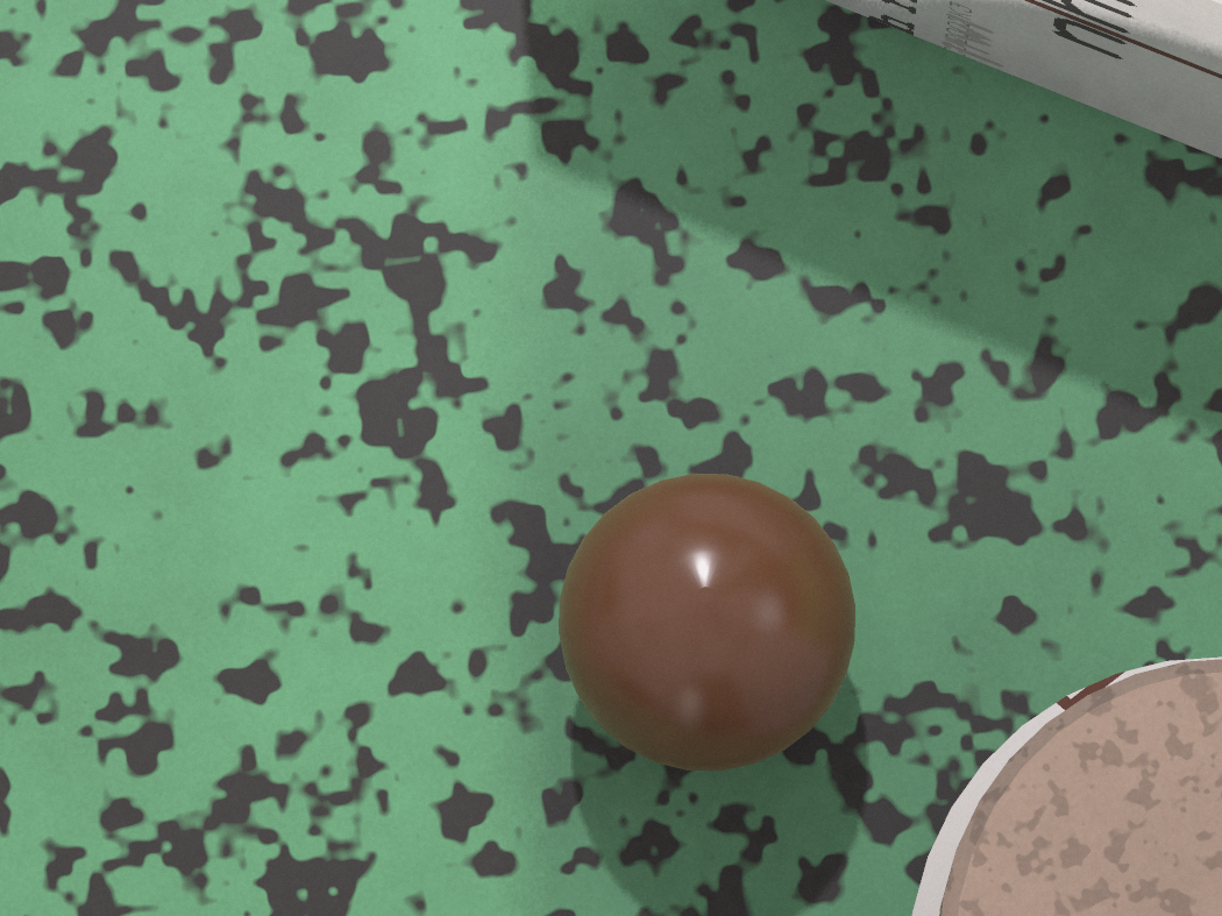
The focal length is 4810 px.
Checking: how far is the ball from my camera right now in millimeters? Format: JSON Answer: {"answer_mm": 670}
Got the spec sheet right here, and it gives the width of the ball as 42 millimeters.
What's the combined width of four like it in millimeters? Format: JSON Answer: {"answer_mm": 168}
